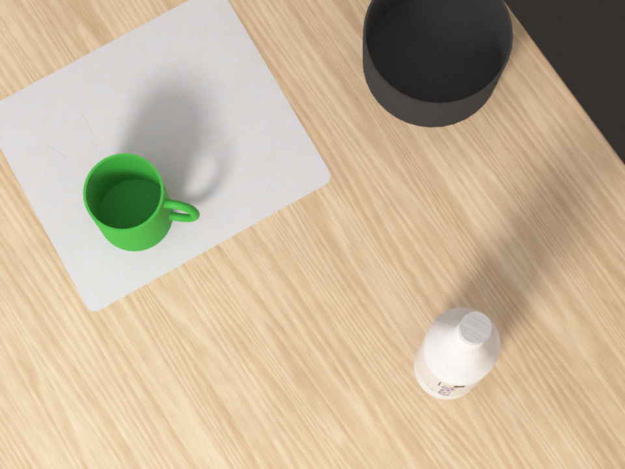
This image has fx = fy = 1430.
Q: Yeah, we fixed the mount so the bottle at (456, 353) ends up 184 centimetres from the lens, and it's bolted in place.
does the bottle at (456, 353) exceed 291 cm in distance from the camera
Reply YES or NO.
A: NO
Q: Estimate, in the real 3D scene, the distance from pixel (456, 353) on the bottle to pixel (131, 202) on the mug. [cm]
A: 61 cm
